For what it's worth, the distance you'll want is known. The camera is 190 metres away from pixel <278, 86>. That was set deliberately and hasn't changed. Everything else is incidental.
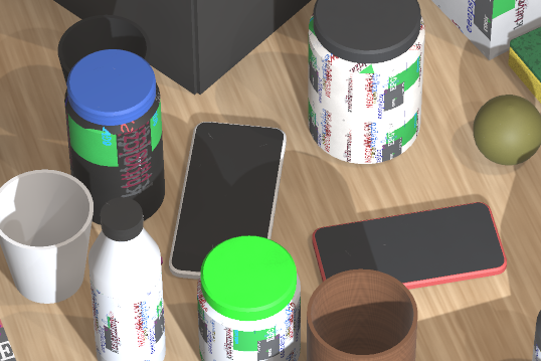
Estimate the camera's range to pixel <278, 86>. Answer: I think there's been a mix-up: it looks like 2.4 metres, not 190 metres.
